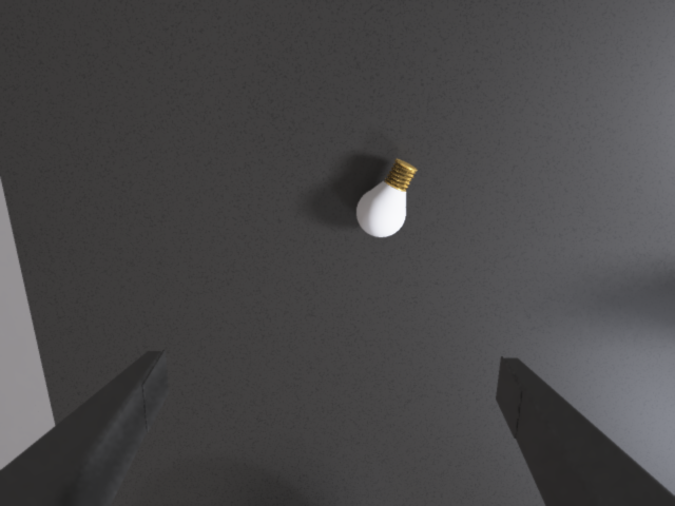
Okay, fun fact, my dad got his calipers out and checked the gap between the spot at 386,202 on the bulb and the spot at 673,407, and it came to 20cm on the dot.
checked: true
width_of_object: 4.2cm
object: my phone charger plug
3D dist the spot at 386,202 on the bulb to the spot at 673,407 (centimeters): 20
